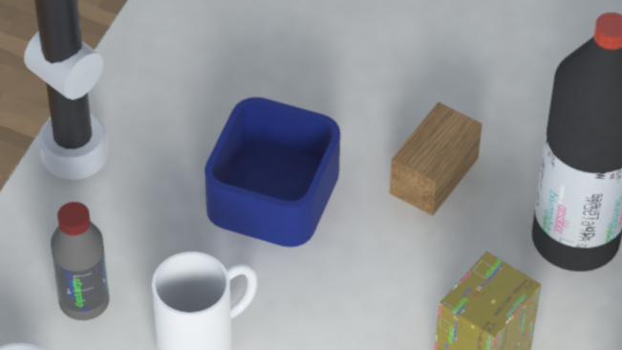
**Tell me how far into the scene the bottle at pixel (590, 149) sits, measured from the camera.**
1.98 m.

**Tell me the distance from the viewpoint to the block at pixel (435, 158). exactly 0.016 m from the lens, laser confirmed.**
0.016 m can't be right. It looks like about 2.14 m.

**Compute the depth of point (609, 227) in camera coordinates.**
2.08 m.

